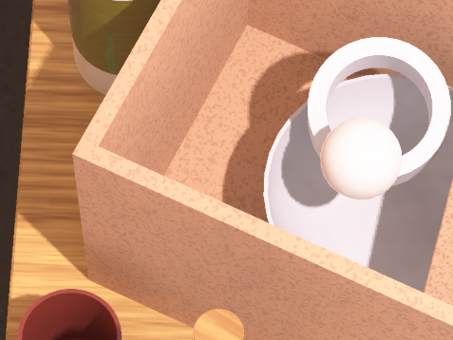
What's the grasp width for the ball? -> About 0.06 m.
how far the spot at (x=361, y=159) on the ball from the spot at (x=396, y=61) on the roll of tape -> About 0.11 m.
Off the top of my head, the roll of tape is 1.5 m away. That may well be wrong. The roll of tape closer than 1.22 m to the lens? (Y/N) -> N.
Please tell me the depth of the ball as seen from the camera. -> About 1.43 m.
